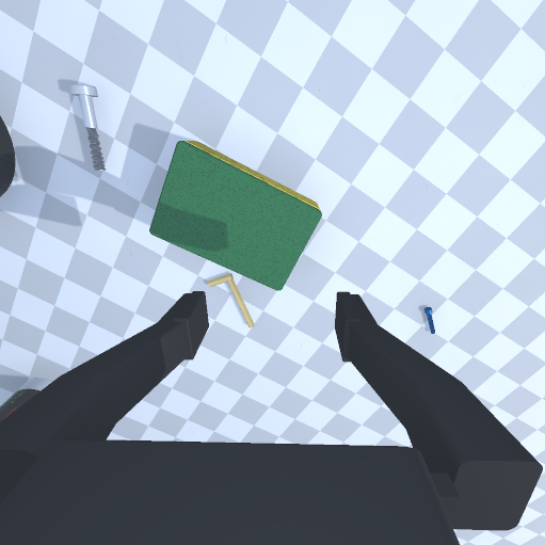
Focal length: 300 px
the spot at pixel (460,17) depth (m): 0.187
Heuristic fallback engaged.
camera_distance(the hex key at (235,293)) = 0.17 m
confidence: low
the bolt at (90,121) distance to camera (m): 0.211
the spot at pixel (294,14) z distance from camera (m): 0.191
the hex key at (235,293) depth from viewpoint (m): 0.263
